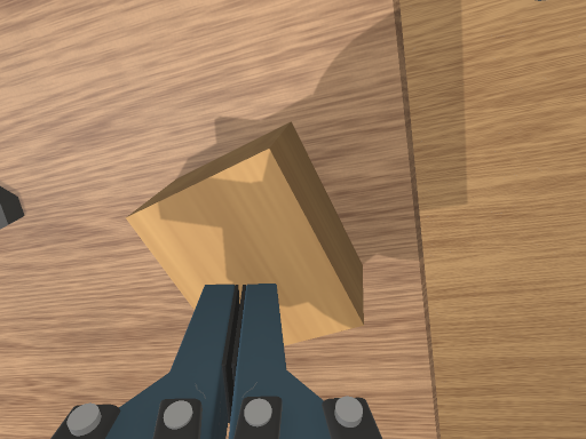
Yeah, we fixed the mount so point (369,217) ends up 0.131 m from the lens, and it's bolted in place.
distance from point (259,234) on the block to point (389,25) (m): 0.072
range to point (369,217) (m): 0.131
